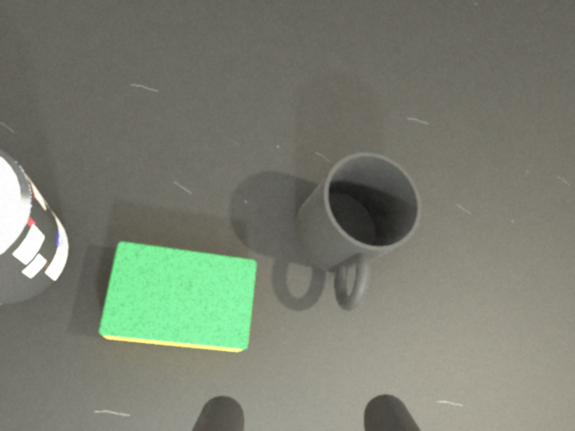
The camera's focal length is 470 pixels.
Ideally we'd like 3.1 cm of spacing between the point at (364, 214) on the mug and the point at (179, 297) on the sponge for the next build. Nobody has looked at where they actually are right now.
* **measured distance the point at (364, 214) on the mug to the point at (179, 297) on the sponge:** 17.6 cm
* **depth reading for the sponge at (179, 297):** 32.2 cm
